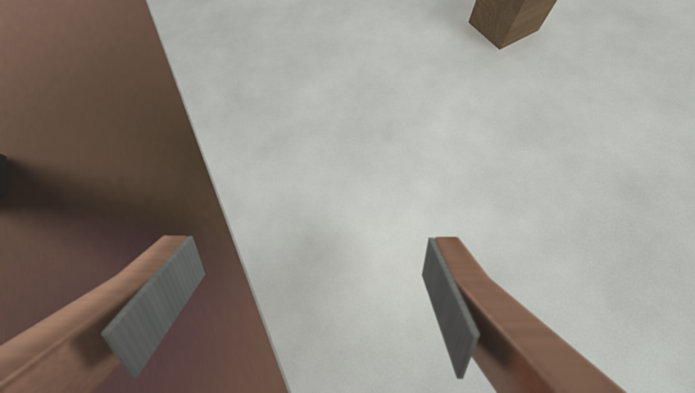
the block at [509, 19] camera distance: 171 millimeters
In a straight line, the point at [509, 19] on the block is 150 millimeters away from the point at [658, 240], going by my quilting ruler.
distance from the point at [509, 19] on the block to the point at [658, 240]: 150 millimeters
